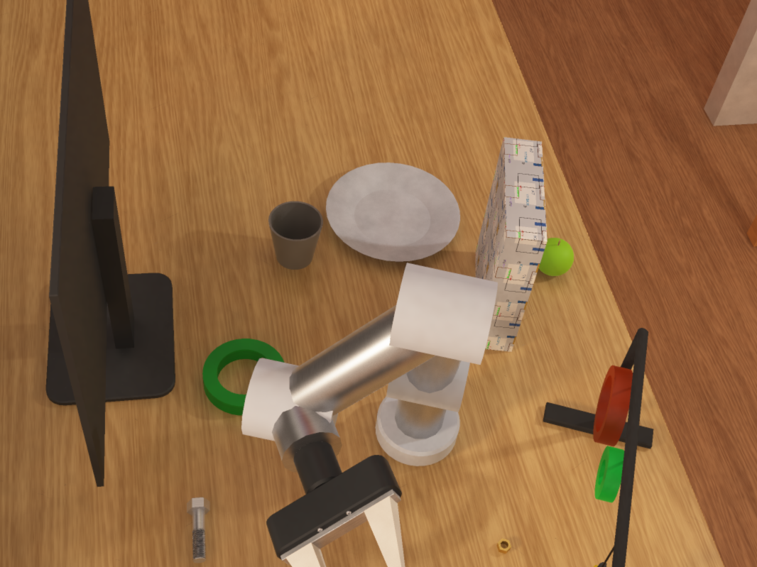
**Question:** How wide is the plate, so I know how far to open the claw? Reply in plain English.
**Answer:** The span of the plate from edge to edge is 0.22 meters.

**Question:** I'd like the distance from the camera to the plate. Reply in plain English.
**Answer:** Measured from the camera, the plate is 1.71 meters away.

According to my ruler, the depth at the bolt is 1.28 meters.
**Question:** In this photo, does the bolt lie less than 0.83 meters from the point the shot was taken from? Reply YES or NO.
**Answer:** NO

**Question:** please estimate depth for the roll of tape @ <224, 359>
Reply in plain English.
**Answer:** The distance from the camera to the roll of tape @ <224, 359> is 1.44 meters.

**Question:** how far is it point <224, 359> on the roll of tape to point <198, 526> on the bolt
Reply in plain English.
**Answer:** From point <224, 359> on the roll of tape to point <198, 526> on the bolt it is 0.25 meters.

